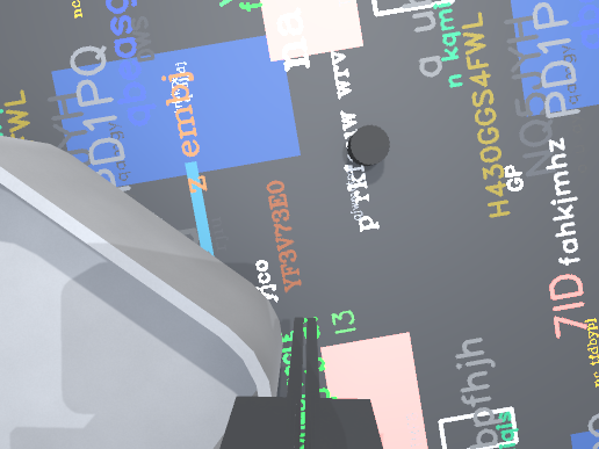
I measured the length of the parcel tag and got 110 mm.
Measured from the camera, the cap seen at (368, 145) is 183 mm away.
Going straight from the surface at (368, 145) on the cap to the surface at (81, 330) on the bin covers 153 mm.
